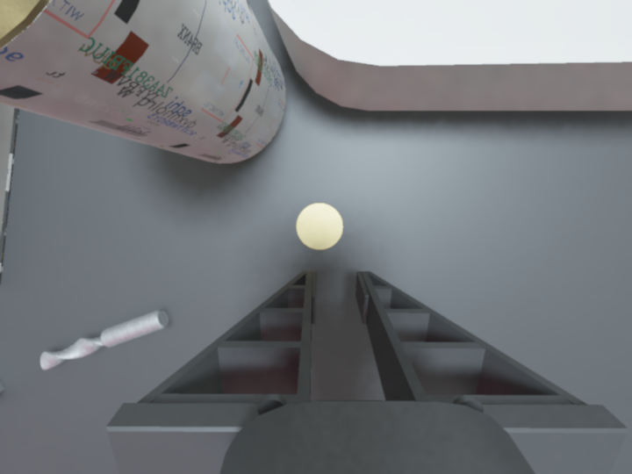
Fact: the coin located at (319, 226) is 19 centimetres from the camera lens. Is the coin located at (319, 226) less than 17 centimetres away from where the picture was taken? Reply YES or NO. NO
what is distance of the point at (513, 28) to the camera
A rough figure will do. About 16 centimetres
